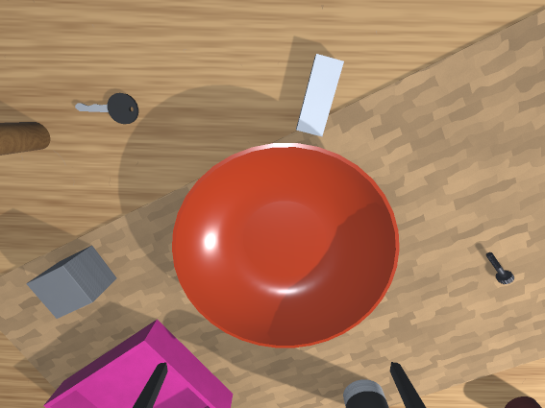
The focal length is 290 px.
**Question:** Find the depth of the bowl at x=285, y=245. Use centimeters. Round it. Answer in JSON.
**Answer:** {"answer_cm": 28}

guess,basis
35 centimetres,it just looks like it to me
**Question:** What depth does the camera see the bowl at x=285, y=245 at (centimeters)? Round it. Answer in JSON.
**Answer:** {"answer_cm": 28}

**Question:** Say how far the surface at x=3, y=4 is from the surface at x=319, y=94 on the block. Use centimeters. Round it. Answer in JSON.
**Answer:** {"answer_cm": 26}

